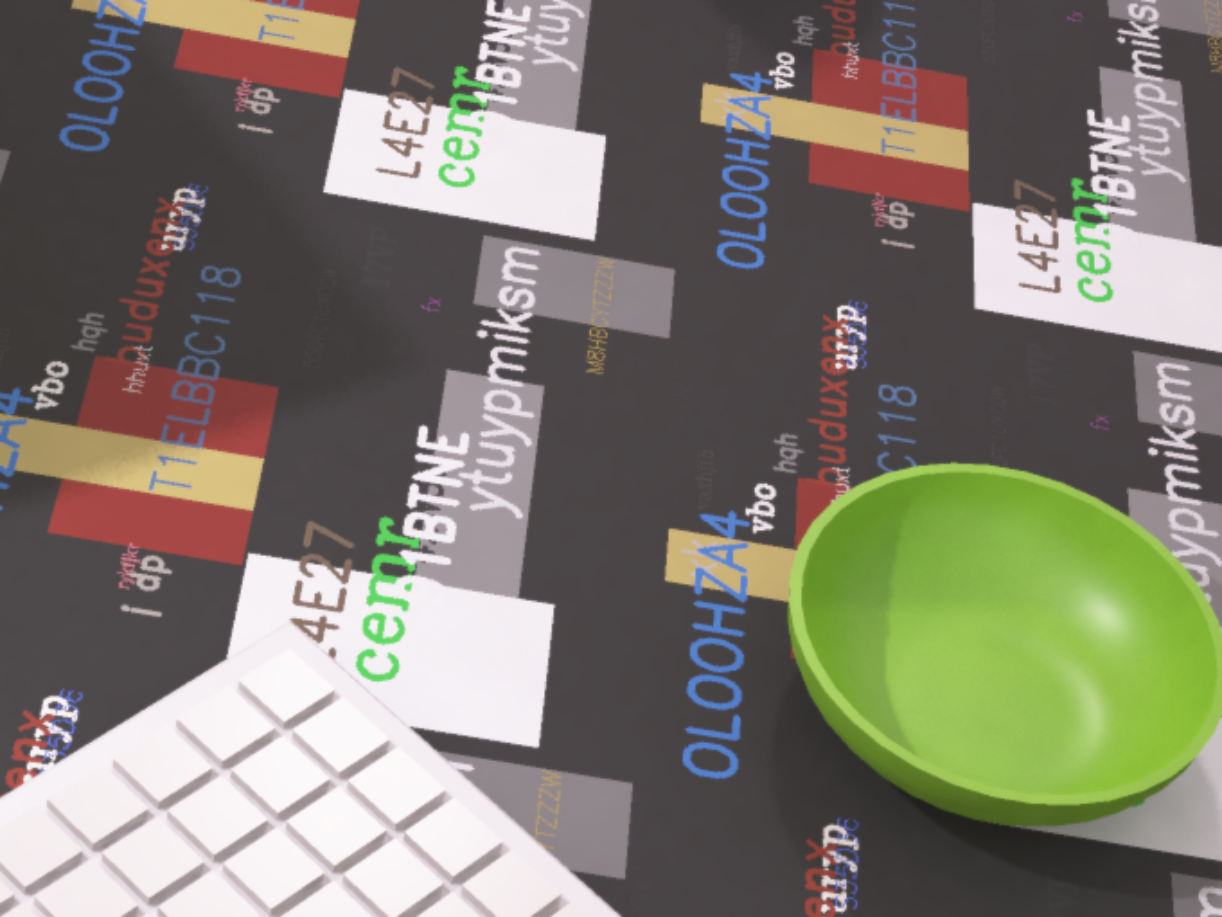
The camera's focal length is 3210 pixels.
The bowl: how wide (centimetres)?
10.9 centimeters.
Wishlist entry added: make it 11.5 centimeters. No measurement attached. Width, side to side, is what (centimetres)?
10.9 centimeters.
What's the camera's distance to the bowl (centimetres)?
82.4 centimeters.
